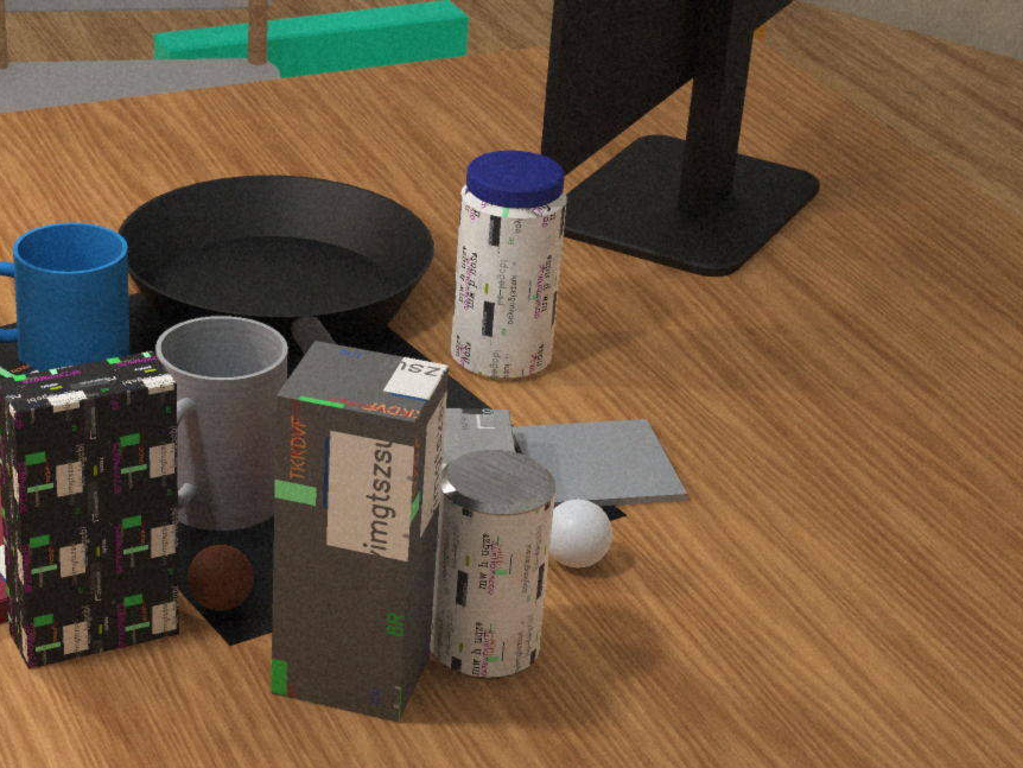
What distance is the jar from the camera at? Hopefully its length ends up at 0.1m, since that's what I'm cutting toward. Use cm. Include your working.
Actual span ≈ 16.3 cm
Opposite edges: (498, 380), (517, 150)
Apparent span = √((517 − 498)² + (380 − 150)²) = 231 px
Focal length ≈ 2220 px
Distance from the camera = focal length × actual span ÷ apparent span = 2220 × 16.3 ÷ 231 = 156.6 cm
